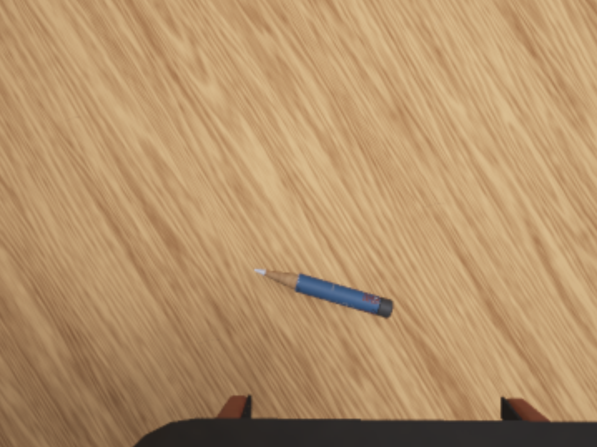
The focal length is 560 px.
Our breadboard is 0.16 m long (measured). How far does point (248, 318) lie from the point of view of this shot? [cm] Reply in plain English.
The depth is 37.2 centimeters.
